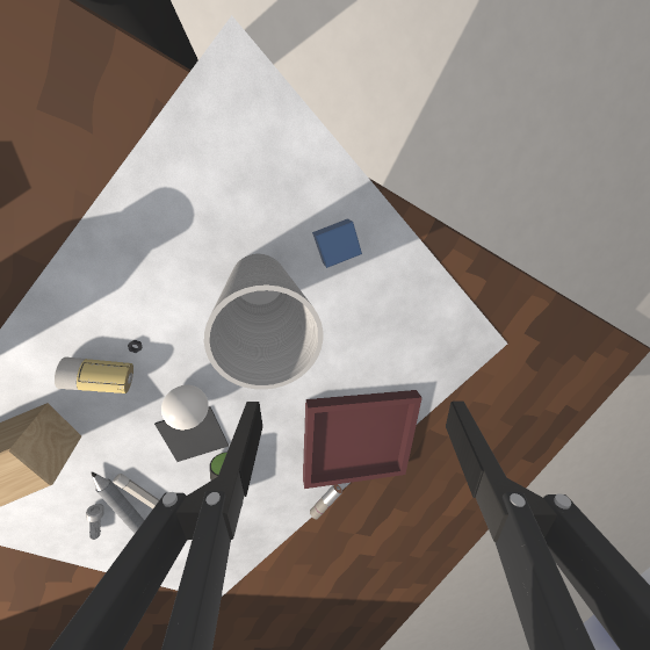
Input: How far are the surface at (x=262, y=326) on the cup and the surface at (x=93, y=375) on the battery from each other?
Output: 14.5 centimetres
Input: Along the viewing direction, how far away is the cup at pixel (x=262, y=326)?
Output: 26.6 centimetres
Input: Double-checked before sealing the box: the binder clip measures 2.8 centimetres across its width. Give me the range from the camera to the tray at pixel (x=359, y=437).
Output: 39.4 centimetres
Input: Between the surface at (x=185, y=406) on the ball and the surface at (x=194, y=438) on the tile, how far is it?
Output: 7.4 centimetres
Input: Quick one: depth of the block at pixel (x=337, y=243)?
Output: 27.4 centimetres
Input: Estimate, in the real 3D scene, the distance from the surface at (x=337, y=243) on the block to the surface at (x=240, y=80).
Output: 12.9 centimetres
